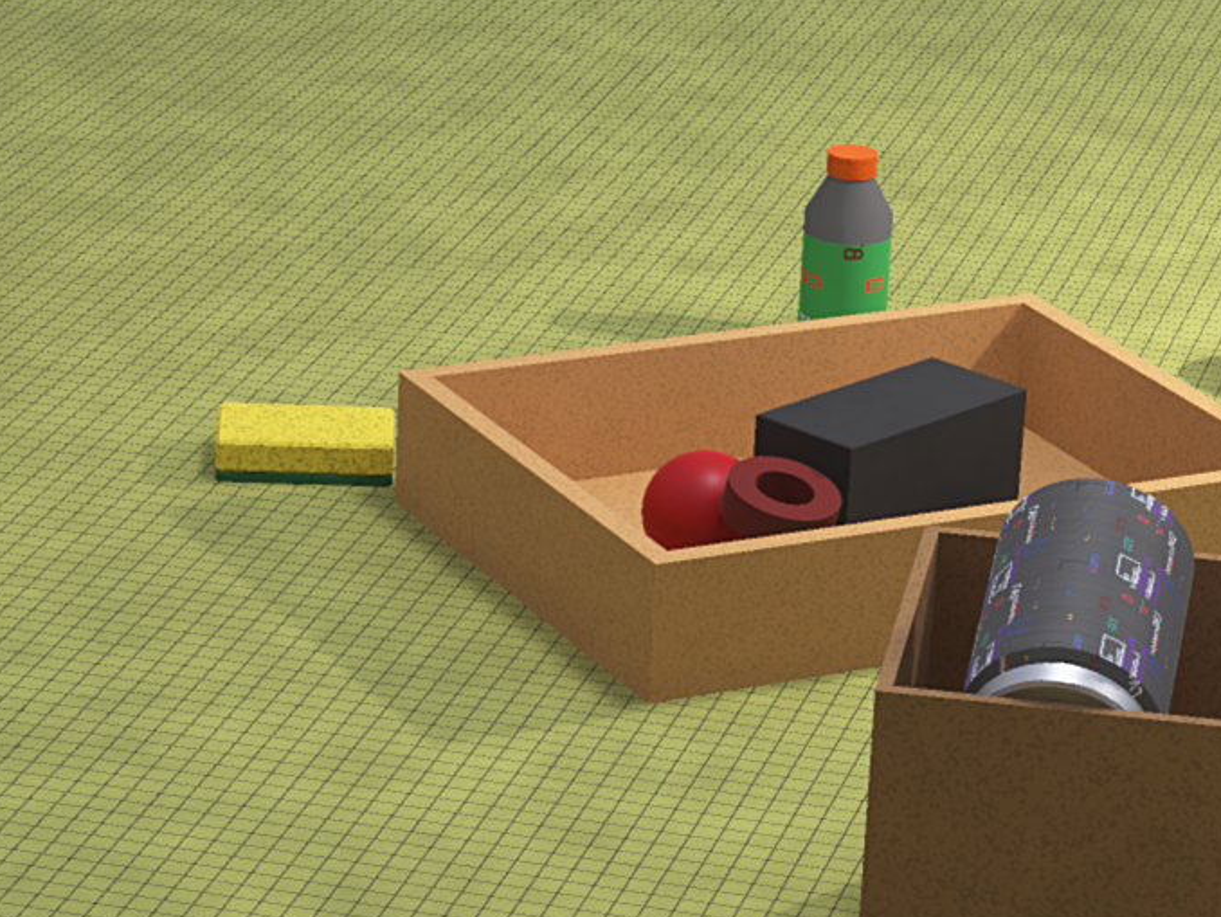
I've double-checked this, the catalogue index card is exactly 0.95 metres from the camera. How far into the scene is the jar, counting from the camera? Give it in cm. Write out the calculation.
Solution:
True span ~ 8.6 cm
Opposite edges: (991, 578), (1186, 613)
Span in pixels = sqrt((1186 - 991)**2 + (613 - 578)**2) = 198 px
Focal length ~ 5280 px
Depth = focal length * true span / span in pixels = 5280 * 8.6 / 198 = 229.3 cm
